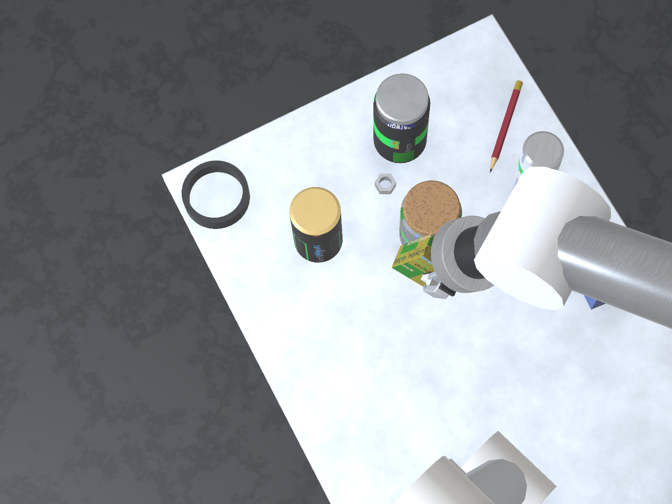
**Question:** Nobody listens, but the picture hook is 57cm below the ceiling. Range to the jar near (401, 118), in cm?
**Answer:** 171

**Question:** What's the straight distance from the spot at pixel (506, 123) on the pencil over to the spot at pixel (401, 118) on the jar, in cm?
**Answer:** 21

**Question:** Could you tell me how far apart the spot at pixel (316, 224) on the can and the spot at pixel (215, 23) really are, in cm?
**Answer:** 136

